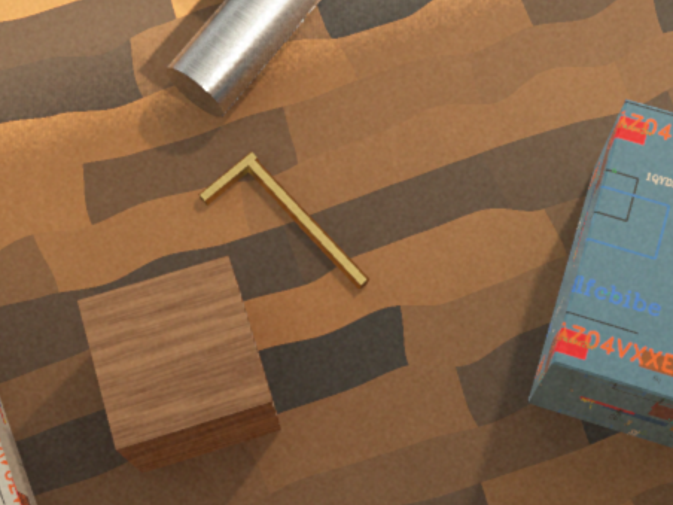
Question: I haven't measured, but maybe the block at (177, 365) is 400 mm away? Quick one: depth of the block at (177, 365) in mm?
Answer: 416

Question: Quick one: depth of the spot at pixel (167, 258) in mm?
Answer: 480

